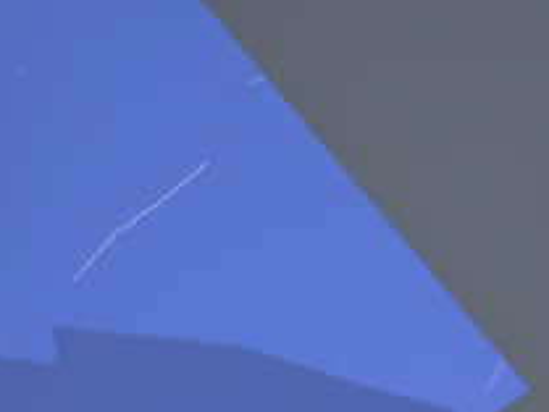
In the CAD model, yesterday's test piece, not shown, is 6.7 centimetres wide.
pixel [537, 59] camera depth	15.6 centimetres
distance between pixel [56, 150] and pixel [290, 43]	5.1 centimetres
